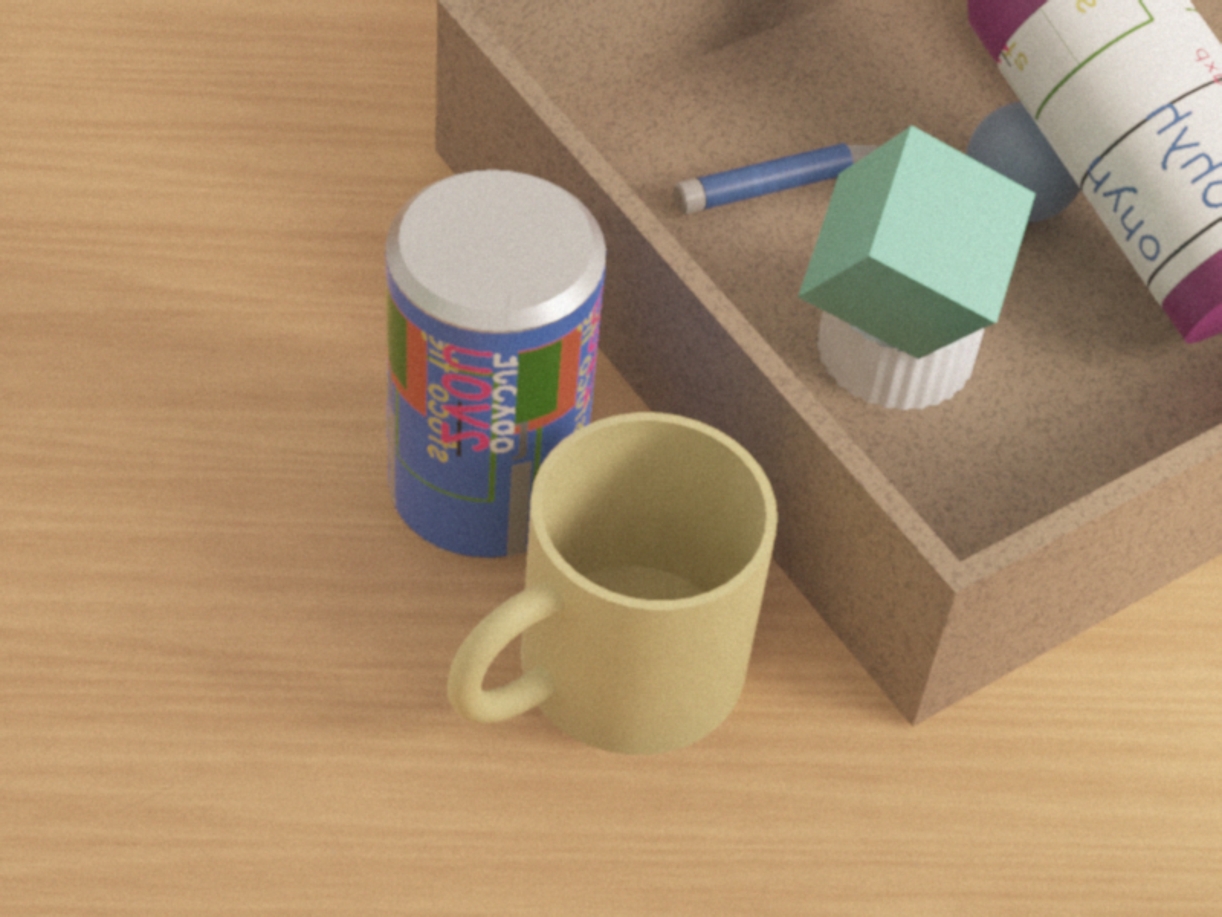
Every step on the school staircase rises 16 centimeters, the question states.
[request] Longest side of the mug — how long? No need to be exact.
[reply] 11 centimeters
